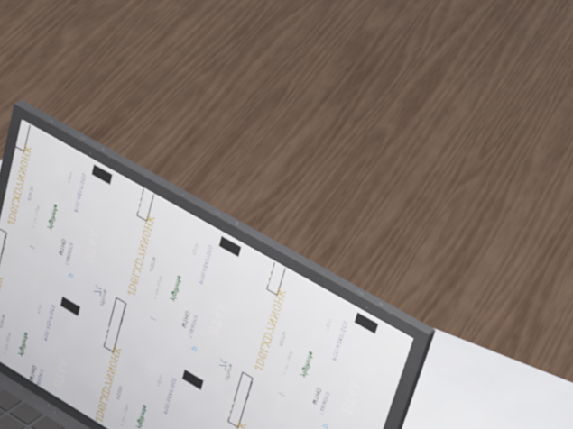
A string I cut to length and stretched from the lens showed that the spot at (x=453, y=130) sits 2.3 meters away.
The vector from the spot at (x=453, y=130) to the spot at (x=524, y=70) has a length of 0.2 meters.
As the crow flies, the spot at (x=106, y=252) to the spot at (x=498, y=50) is 1.5 meters.
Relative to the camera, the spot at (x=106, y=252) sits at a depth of 1 meter.
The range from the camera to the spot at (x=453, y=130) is 2.3 meters.
